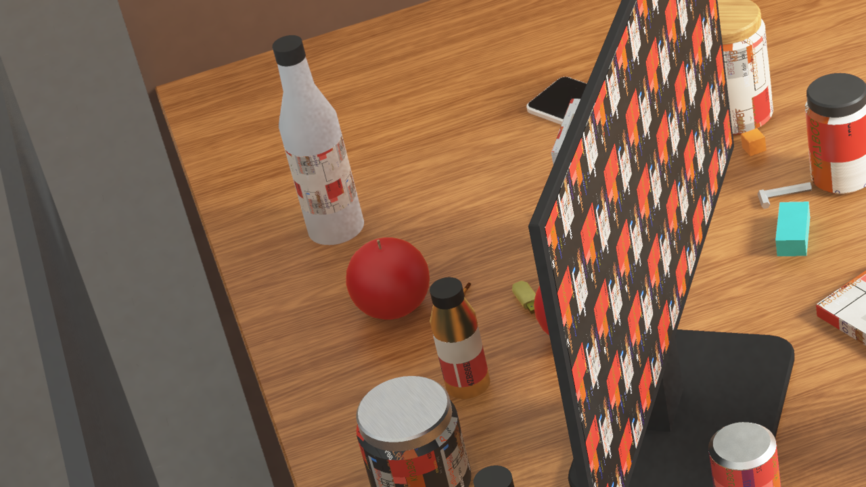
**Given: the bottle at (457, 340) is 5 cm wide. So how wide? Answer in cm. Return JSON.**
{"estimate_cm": 5}

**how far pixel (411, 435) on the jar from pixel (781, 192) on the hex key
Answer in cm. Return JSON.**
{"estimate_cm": 65}

